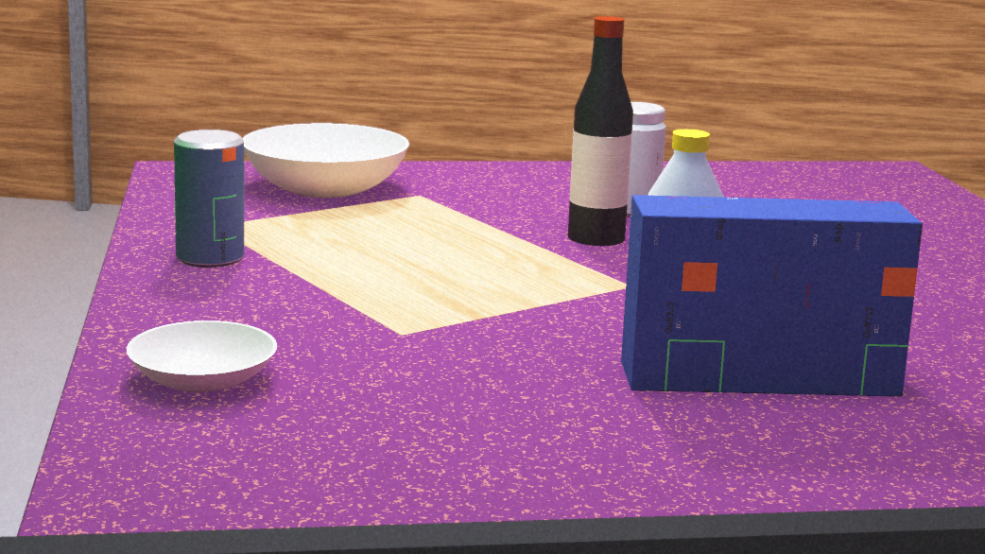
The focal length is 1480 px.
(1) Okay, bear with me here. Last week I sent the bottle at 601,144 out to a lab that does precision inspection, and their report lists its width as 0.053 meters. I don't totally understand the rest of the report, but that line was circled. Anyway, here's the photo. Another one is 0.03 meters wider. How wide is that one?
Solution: 0.083 meters
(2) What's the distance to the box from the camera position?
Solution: 1.034 meters
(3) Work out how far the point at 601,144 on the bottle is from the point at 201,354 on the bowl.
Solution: 0.458 meters
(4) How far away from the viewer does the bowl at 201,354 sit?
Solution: 1.076 meters
